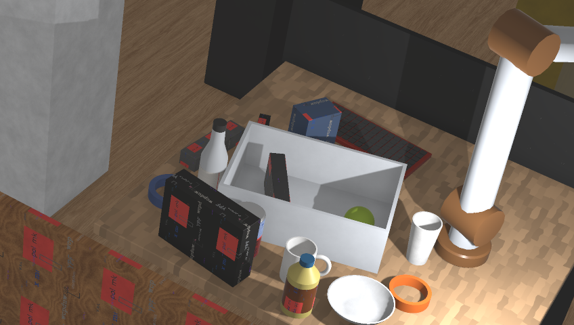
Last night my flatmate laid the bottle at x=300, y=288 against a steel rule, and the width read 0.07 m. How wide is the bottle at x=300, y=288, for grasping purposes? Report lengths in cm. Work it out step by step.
True size ≈ 7.0 cm, as given
There's nothing to calculate: the width is 7.0 cm.
